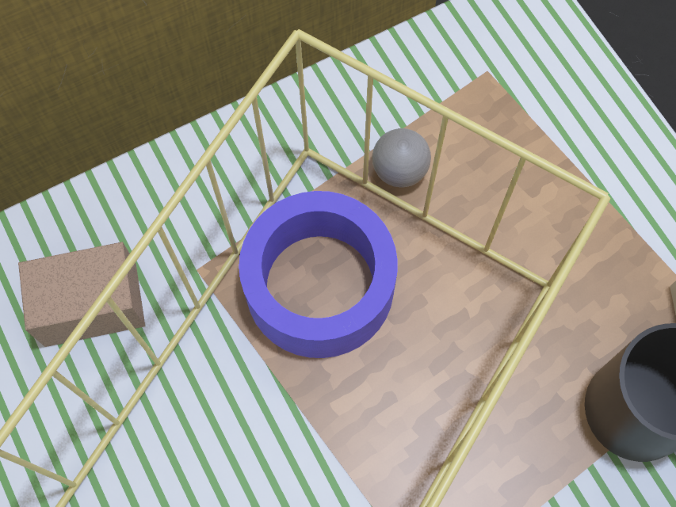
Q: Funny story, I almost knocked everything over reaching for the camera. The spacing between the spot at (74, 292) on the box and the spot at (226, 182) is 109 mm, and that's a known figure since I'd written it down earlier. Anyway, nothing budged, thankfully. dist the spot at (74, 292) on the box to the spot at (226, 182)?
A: 109 mm
